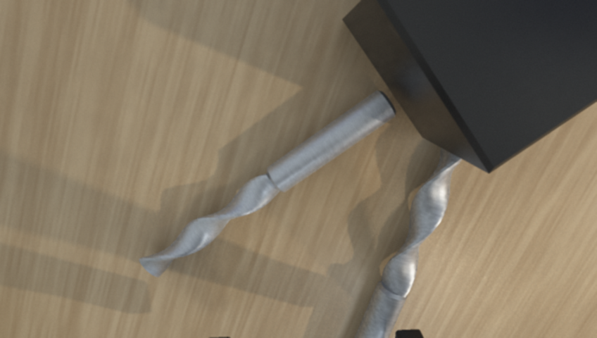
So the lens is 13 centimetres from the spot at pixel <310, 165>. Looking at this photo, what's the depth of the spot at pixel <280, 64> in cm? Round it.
13
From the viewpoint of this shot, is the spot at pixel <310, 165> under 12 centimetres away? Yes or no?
No.
